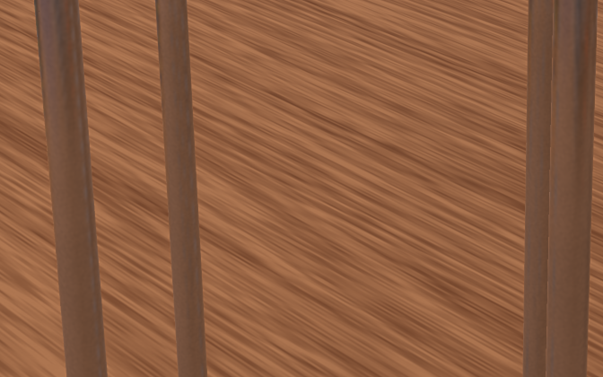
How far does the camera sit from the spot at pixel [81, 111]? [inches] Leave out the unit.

12.1

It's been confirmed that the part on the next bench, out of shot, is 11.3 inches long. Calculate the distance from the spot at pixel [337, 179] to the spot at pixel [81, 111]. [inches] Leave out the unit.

14

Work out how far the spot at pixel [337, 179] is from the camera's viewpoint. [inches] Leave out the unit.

26

